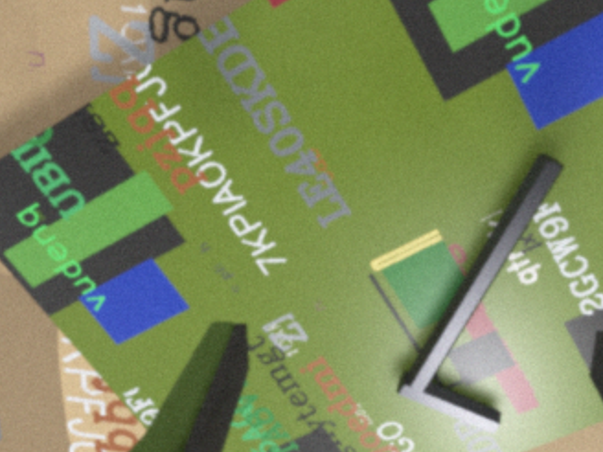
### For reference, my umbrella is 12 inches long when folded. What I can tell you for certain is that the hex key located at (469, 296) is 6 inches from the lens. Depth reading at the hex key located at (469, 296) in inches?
6 inches

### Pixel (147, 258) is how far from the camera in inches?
approx. 7 inches

